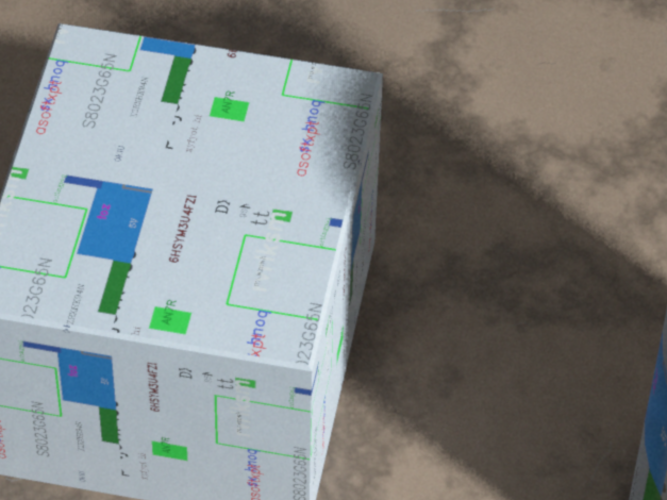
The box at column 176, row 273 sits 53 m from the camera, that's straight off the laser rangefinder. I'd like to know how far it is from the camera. About 52.8 centimetres, going by the photo. Is 53 m a typo?
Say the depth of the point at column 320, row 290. 52.6 centimetres
